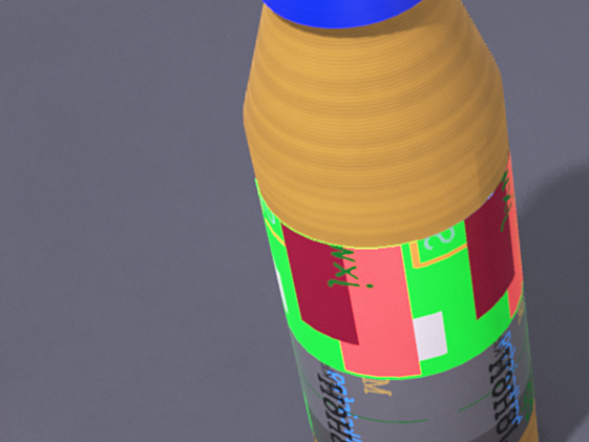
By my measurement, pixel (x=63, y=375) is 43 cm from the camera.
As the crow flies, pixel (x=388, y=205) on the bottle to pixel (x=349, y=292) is 2.2 cm.
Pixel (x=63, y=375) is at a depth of 43 cm.
